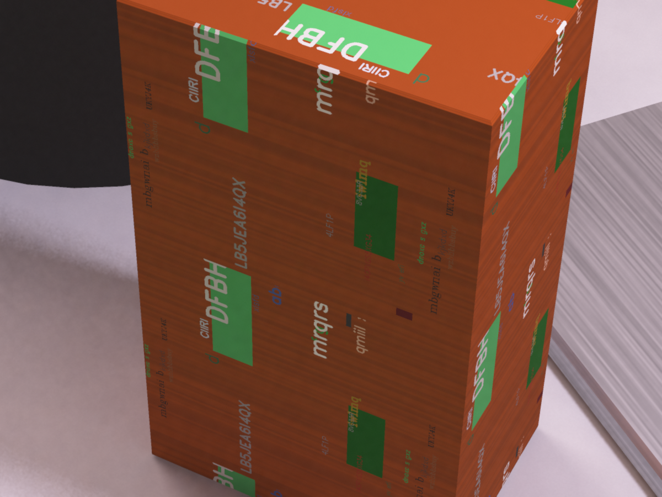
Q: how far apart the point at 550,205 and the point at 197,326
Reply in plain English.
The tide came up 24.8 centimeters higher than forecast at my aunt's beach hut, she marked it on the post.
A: Estimated: 10.3 centimeters.
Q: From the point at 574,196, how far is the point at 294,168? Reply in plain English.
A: Approximately 20.4 centimeters.
